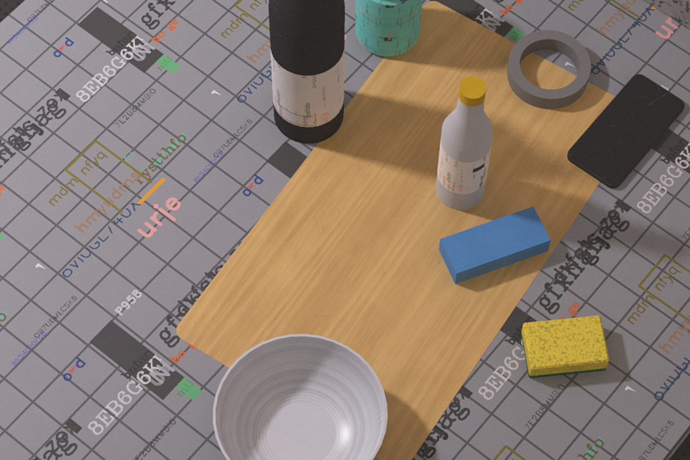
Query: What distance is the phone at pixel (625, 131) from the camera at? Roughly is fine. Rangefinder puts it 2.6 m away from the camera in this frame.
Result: 2.6 m
